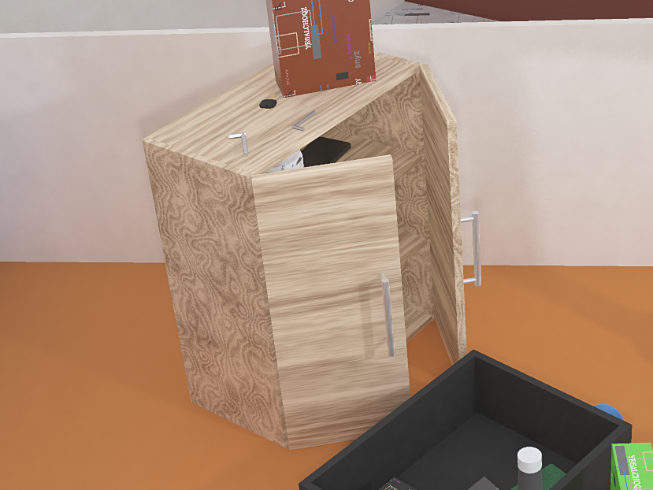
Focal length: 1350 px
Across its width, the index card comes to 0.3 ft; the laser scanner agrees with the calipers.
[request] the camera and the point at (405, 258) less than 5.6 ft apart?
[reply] no
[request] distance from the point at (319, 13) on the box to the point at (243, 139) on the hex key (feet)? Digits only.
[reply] 0.8
